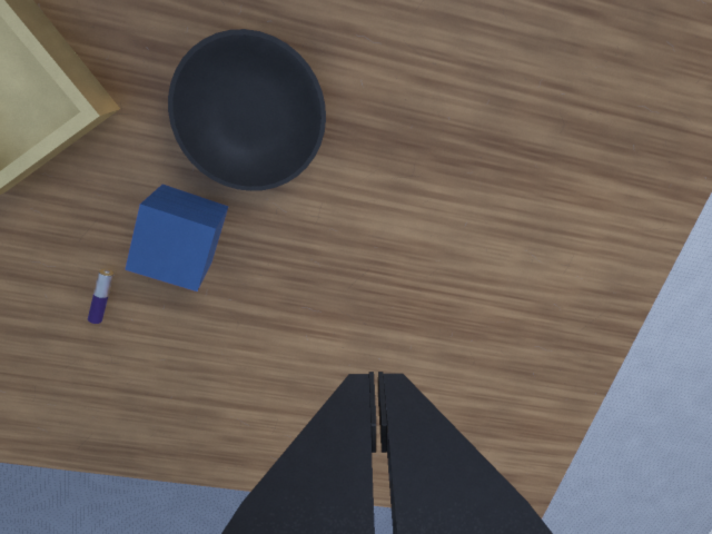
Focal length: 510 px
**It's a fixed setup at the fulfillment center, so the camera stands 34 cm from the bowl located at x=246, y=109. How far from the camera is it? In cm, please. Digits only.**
34

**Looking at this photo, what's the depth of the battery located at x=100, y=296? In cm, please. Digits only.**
38.3

